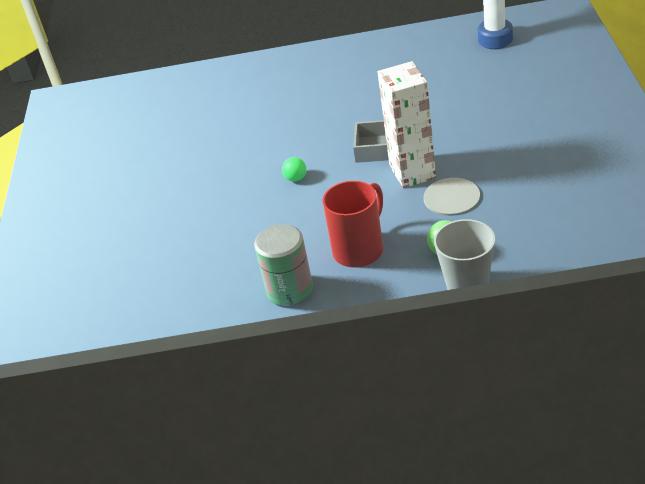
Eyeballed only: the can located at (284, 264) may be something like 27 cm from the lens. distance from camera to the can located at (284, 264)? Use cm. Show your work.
True span ≈ 7.2 cm
Edges: (261, 270), (307, 259)
Span in pixels = √((307 − 261)² + (270 − 259)²) = 47 px
Focal length ≈ 1010 px
Depth = focal length × true span / span in pixels = 1010 × 7.2 / 47 = 154.7 cm
